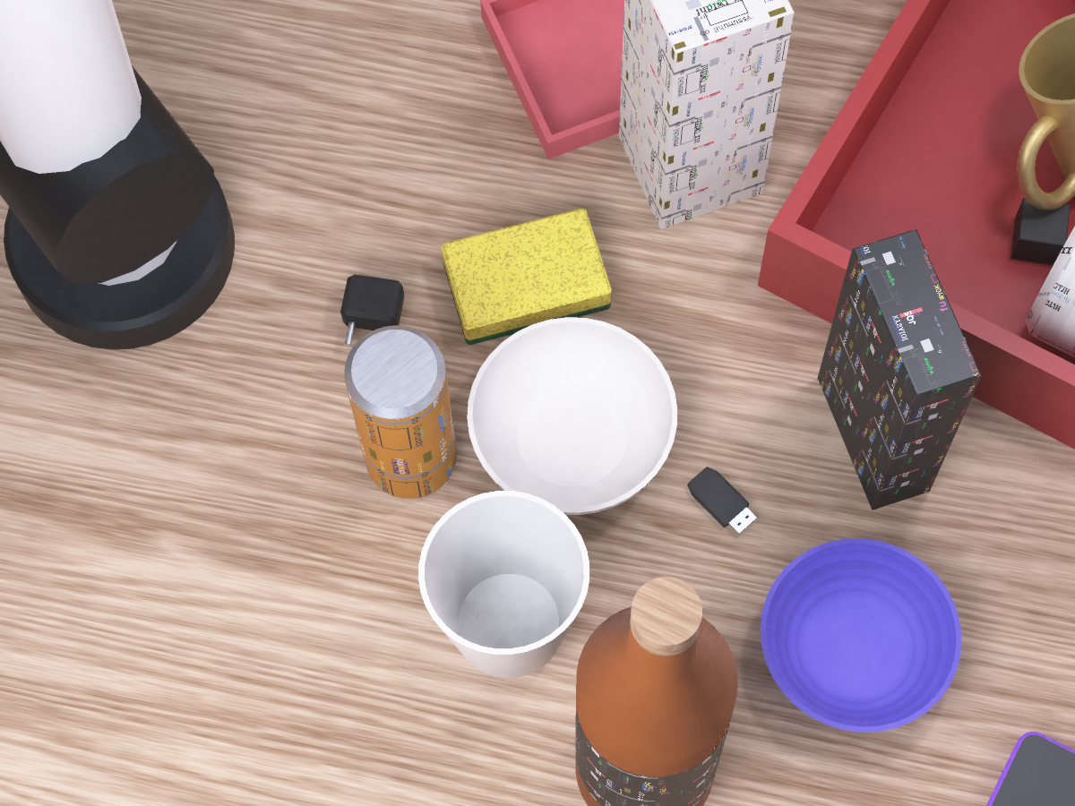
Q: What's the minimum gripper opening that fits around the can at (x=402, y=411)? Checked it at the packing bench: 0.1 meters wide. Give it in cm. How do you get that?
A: Real size = 10.0 cm (given)
No estimate is needed, so the answer is 10.0 cm.
